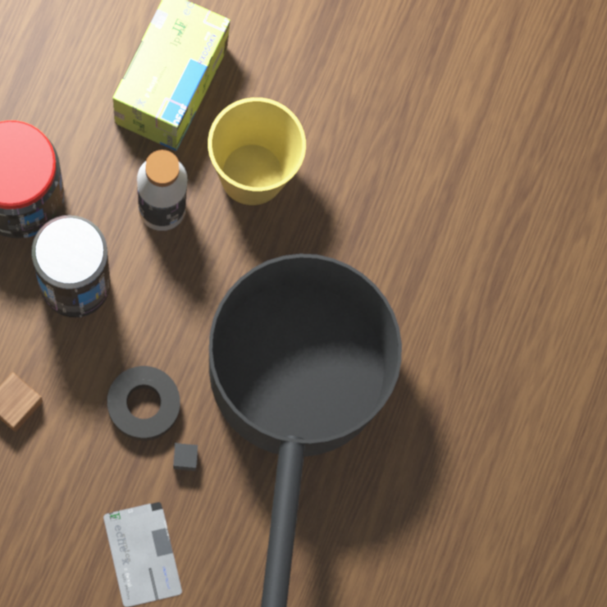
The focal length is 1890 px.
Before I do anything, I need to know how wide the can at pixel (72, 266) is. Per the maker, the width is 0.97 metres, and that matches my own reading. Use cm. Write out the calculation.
0.97 metres can't be right, so I'll go by the picture.
Distance: about 164.5 cm
Edge pixels: (35, 270), (108, 262)
Span in the image = sqrt((108 - 35)^2 + (270 - 262)^2) = 73 px
Real span = distance * span in the image / focal length = 164.5 * 73 / 1890 = 6.4 cm
